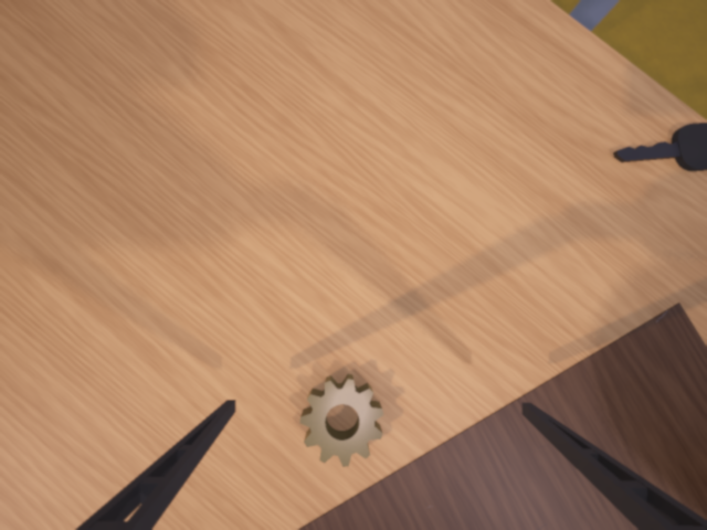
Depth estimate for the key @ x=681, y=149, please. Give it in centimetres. Maybe 14.7 centimetres.
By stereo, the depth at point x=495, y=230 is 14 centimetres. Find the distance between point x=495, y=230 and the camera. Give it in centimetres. Based on your figure, 14 centimetres.
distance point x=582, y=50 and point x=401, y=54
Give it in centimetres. Straight line: 8.6 centimetres.
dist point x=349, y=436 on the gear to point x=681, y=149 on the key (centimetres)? 19 centimetres
